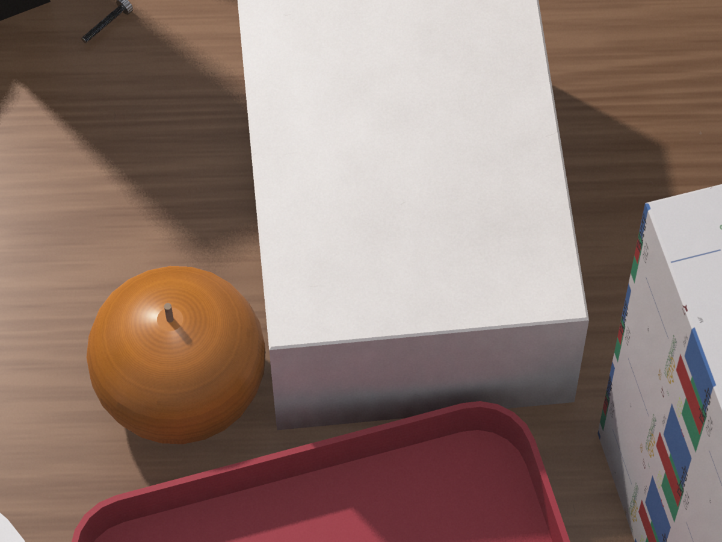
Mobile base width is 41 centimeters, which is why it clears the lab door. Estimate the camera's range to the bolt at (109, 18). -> 94 centimeters
